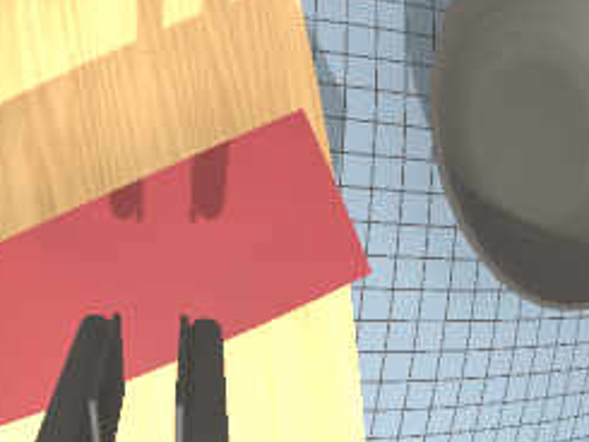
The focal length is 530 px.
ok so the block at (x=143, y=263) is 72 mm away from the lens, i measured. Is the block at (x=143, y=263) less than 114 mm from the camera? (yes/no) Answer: Yes
